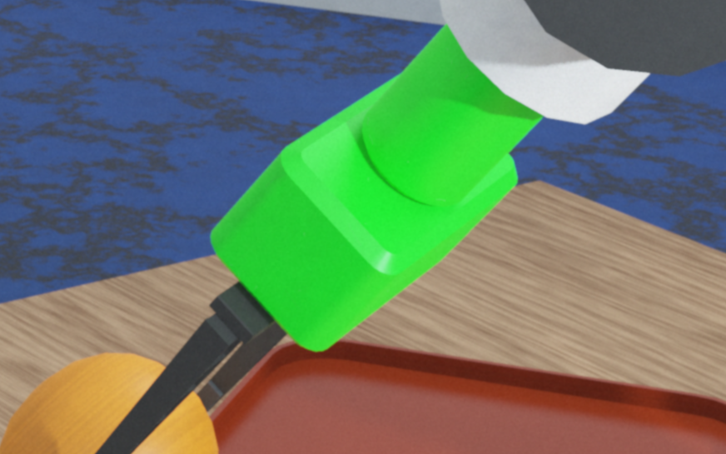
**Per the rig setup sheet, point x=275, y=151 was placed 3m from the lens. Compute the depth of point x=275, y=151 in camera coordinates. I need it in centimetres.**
300

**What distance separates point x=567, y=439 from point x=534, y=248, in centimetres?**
21.4

